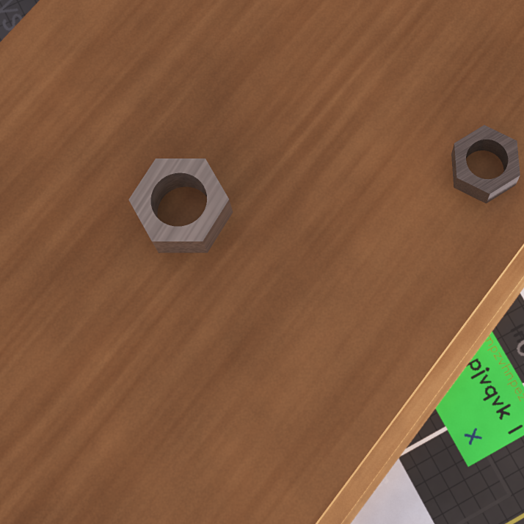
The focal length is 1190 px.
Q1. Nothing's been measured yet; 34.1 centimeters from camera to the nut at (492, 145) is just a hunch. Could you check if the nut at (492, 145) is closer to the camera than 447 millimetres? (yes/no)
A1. yes

